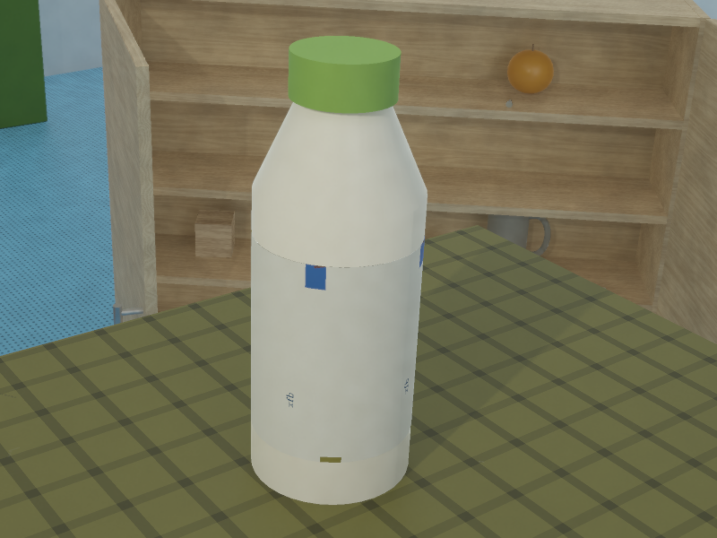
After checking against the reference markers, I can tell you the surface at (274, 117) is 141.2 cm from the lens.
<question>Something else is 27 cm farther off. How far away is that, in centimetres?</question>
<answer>168.2 cm</answer>
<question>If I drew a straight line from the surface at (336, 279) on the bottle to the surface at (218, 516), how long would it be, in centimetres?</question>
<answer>6.2 cm</answer>
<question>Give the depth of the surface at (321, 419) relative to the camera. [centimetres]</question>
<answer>25.4 cm</answer>
